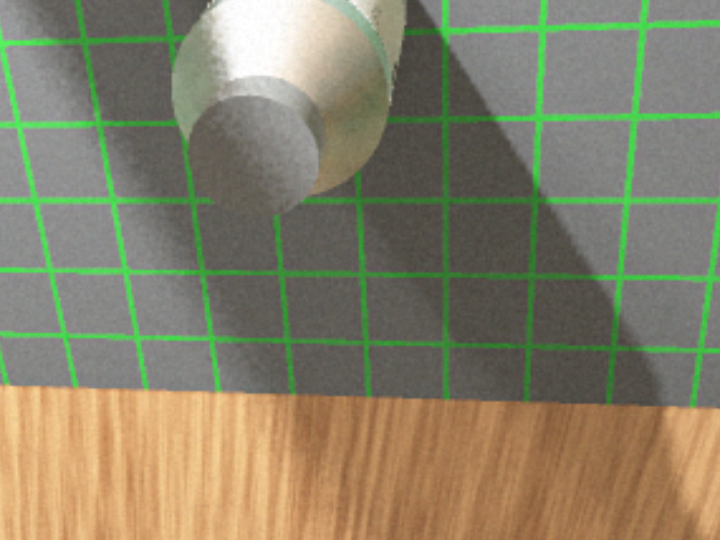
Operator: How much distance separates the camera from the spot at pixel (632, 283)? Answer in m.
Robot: About 0.376 metres.
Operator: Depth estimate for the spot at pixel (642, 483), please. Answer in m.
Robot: About 0.421 metres.
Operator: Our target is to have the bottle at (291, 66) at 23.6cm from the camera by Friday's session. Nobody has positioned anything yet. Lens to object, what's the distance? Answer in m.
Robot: About 0.242 metres.
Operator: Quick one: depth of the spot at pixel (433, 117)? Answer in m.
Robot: About 0.351 metres.
